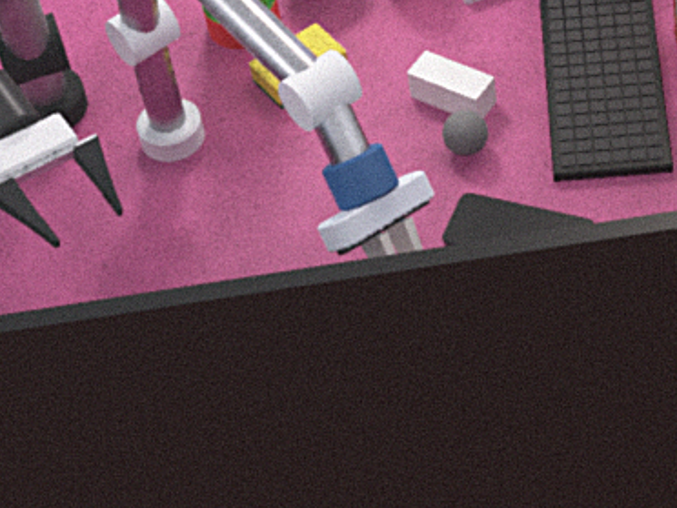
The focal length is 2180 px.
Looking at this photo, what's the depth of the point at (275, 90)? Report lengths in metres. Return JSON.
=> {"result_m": 2.47}
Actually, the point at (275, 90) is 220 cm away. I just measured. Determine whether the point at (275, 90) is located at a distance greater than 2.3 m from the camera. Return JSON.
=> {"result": false}
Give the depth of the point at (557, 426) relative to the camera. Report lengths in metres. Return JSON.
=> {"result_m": 1.89}
